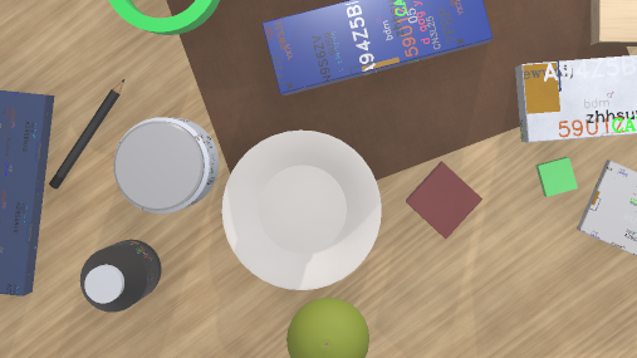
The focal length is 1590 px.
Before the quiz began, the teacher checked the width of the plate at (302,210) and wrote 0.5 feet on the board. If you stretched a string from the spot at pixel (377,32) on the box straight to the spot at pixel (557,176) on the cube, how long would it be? 0.7 feet
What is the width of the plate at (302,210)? 0.5 feet
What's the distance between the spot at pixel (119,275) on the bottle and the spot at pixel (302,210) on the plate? 0.7 feet
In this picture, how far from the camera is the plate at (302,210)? 5.1 feet
